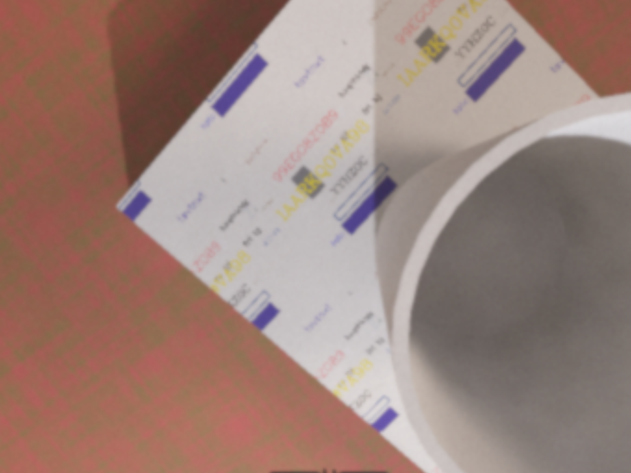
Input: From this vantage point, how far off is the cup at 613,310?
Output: 19.4 cm
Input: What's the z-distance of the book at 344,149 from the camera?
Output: 21.1 cm
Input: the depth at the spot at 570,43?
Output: 24 cm
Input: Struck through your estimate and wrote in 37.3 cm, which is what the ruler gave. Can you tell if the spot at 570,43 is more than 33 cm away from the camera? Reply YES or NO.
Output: YES
